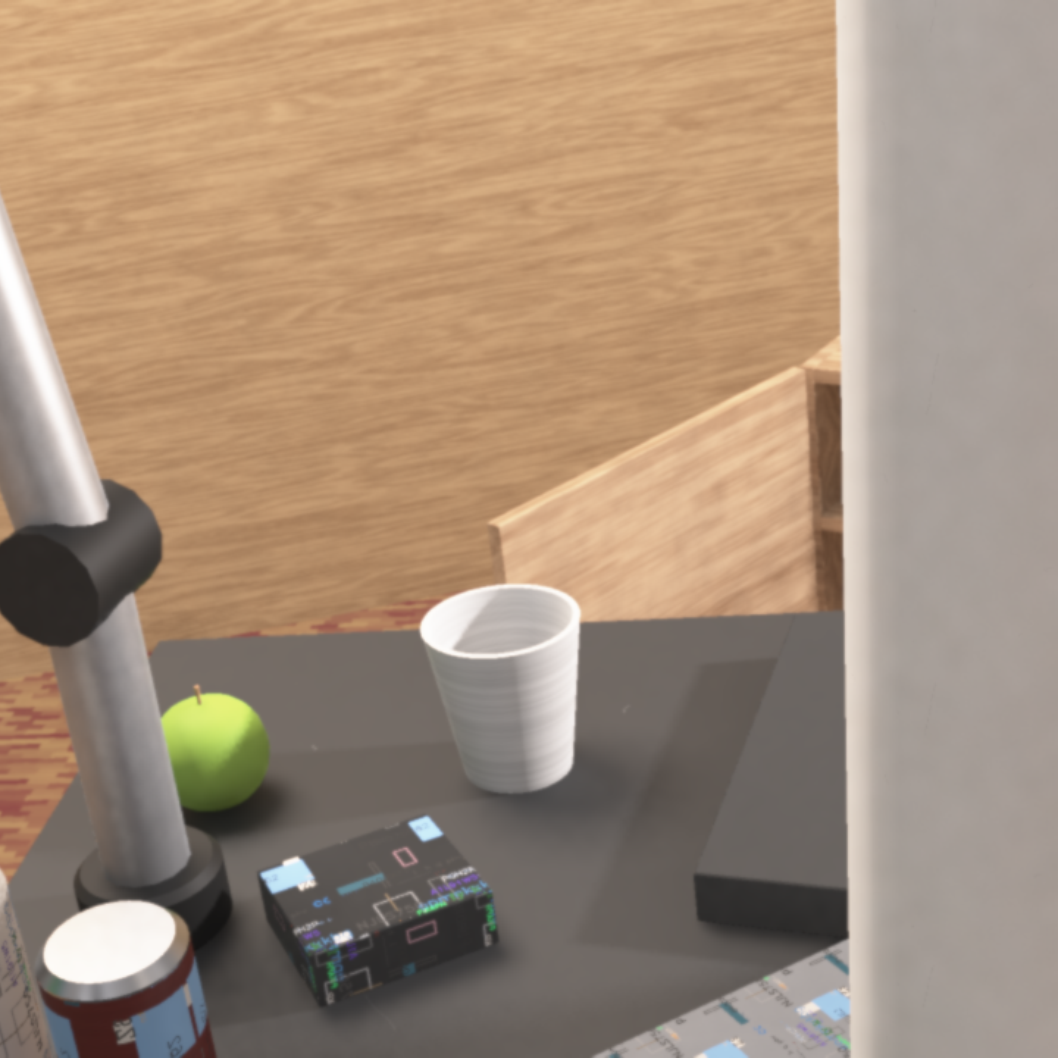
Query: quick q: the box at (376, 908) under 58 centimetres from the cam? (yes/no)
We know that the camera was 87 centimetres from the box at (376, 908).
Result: No.
